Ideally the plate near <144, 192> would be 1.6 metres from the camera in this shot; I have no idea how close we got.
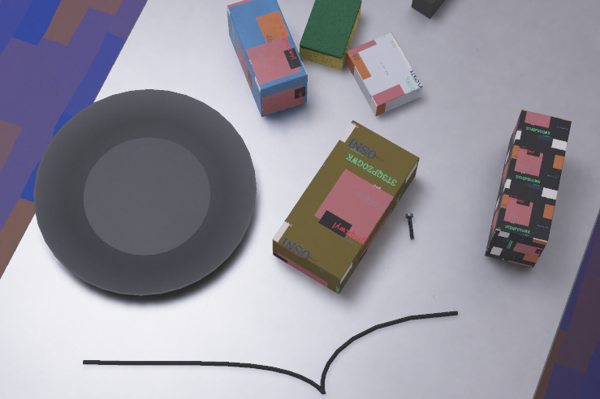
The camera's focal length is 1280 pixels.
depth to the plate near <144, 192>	1.54 metres
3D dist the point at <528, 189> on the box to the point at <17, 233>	1.1 metres
